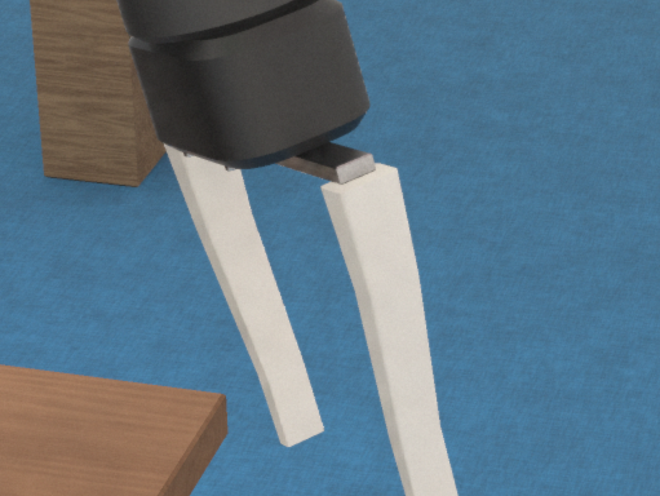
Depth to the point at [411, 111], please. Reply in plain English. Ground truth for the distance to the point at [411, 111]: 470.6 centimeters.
470.6 centimeters.

